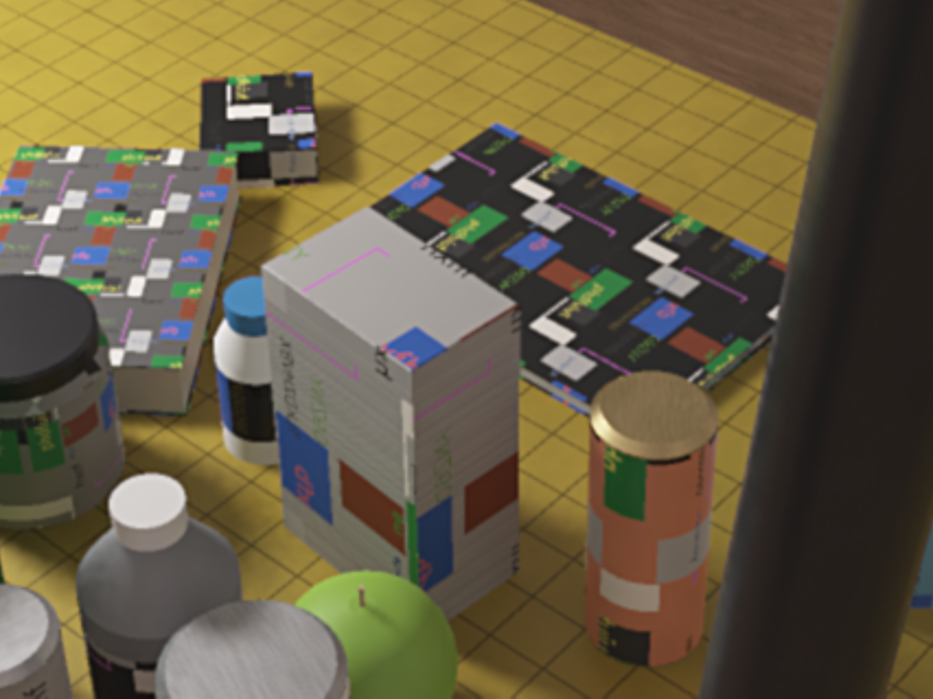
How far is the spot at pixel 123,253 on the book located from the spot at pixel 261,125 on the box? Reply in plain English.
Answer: Somewhere around 0.142m.
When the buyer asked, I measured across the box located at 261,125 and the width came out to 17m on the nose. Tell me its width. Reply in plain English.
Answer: Roughly 0.066m. The 17m figure must have the wrong number or unit.
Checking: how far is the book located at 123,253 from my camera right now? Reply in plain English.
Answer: The book located at 123,253 sits about 1.166m away.
